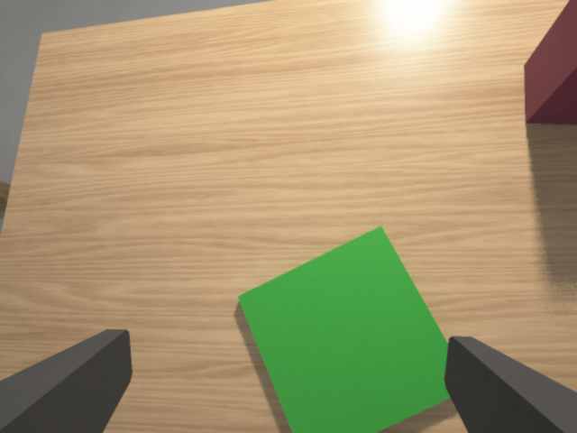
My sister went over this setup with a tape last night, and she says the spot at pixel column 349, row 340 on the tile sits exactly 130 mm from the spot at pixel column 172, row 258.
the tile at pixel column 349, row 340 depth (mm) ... 214
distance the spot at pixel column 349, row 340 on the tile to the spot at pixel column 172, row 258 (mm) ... 130
